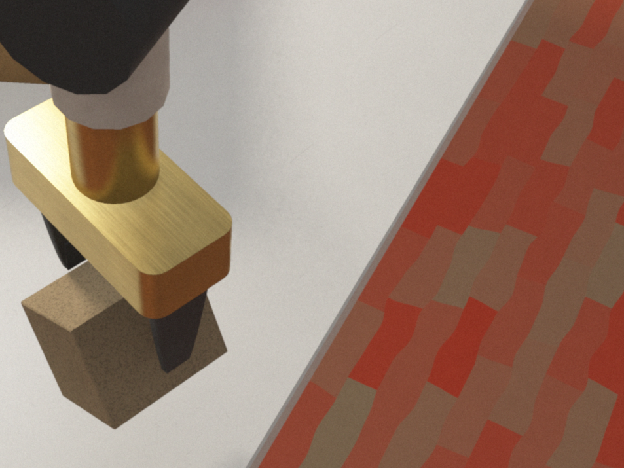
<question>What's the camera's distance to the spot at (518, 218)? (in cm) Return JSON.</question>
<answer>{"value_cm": 215.9}</answer>
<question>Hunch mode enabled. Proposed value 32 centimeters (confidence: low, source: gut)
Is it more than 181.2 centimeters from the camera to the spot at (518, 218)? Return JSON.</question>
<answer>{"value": true}</answer>
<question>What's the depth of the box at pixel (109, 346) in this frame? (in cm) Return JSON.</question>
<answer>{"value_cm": 71.2}</answer>
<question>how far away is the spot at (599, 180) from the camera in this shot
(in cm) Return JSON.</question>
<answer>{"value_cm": 223.6}</answer>
